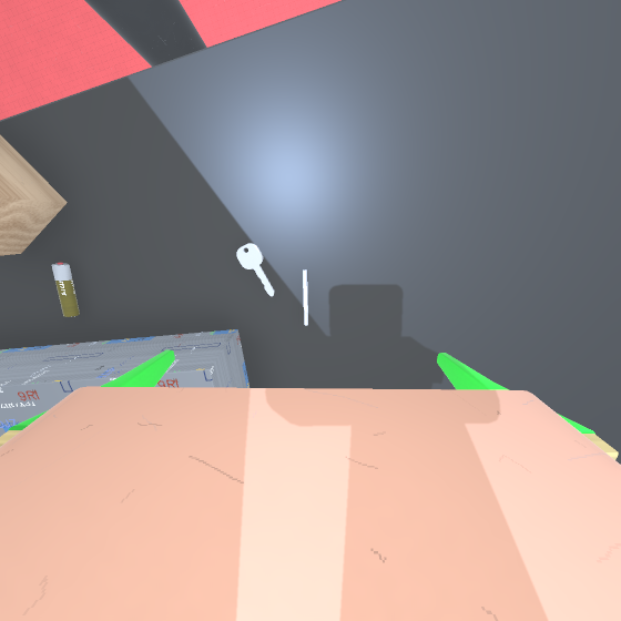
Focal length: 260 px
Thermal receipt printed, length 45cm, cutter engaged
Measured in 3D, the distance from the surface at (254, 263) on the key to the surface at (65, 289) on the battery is 16cm.
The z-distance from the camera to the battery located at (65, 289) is 21cm.
